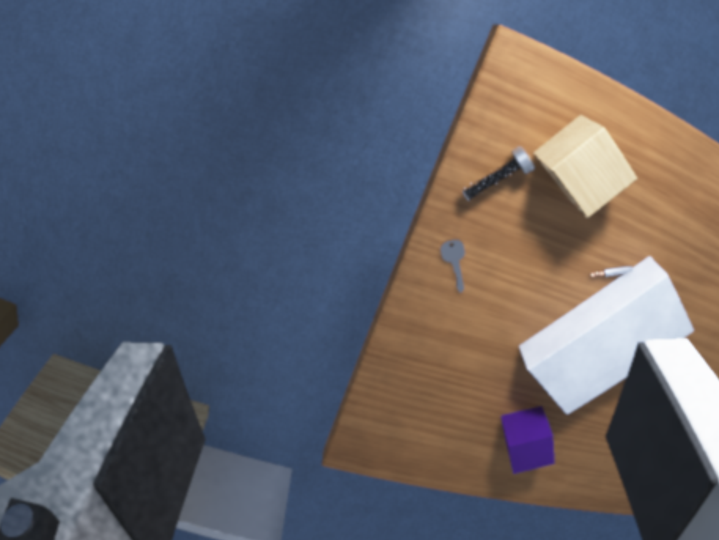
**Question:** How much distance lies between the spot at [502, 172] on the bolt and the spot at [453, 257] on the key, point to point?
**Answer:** 0.089 m

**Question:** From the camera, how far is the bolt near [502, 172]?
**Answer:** 0.384 m

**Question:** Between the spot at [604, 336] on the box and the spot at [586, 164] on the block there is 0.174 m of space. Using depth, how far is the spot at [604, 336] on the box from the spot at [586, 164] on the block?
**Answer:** 0.174 m

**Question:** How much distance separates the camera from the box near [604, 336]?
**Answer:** 0.423 m

